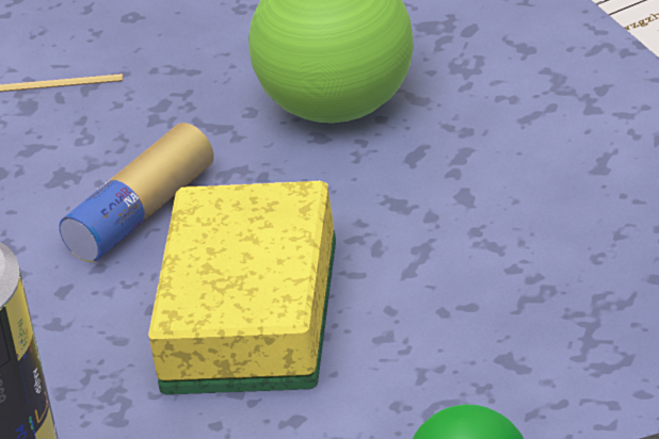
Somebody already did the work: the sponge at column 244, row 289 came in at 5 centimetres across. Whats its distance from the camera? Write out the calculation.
Real span = 5.0 cm (your figure)
Endpoints: (157, 291), (330, 284)
Span in the image = √((330 − 157)² + (291 − 284)²) = 173 px
Focal length ≈ 3290 px
Depth = focal length × real span ÷ span in the image = 3290 × 5.0 ÷ 173 = 95.1 cm
